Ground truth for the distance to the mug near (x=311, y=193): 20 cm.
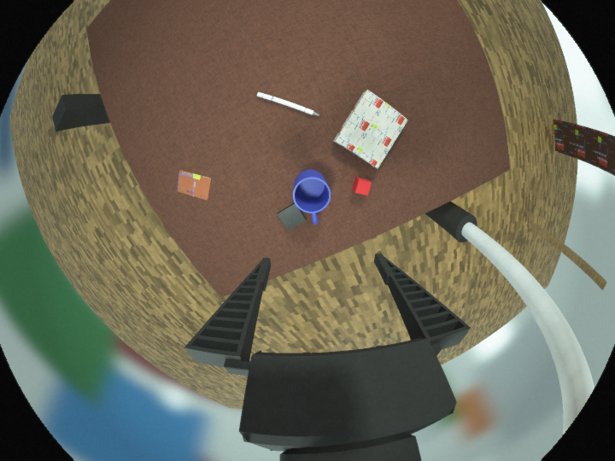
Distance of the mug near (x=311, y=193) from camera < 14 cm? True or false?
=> false
